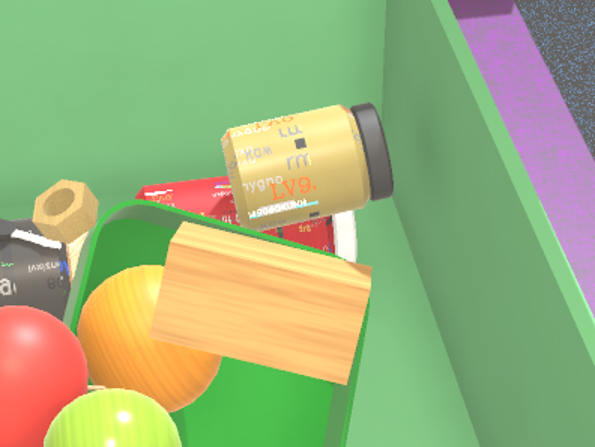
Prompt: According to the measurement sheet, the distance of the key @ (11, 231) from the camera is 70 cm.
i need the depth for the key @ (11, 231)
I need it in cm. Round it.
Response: 70 cm

